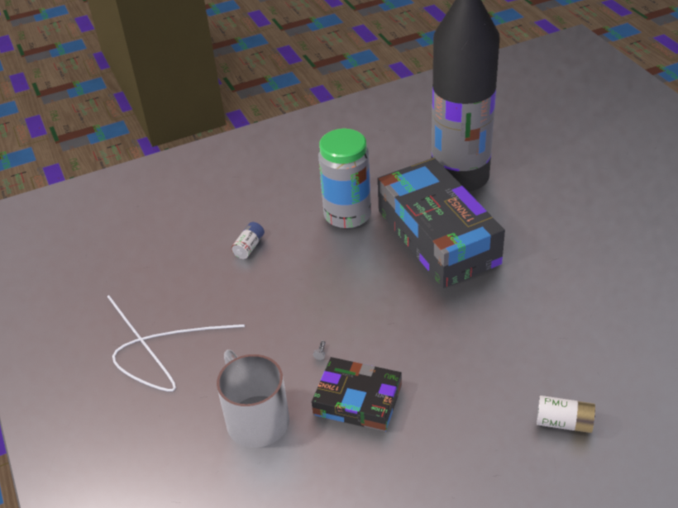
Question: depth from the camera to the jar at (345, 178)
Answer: The jar at (345, 178) sits about 1201 mm away.

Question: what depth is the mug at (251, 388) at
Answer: 1047 mm.

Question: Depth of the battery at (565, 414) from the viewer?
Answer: The battery at (565, 414) sits about 982 mm away.

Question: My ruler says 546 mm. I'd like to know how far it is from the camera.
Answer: Depth: 546 mm.

